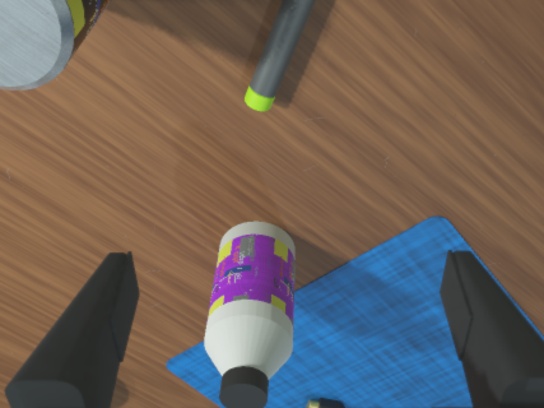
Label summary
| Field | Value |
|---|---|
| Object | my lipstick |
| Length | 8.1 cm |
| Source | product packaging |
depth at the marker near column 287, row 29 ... 36.7 cm
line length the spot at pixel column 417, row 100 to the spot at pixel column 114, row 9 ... 19.9 cm
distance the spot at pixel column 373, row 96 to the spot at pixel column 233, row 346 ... 18.4 cm
